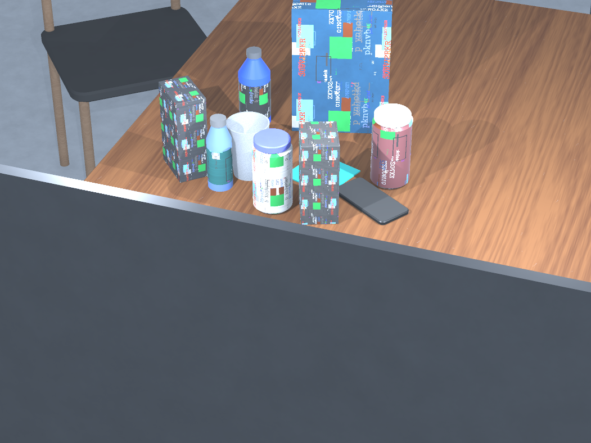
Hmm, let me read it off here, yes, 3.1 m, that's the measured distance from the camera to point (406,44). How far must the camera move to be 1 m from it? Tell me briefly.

That comes to 2.1 m.

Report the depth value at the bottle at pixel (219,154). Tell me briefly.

That's 2.57 m.

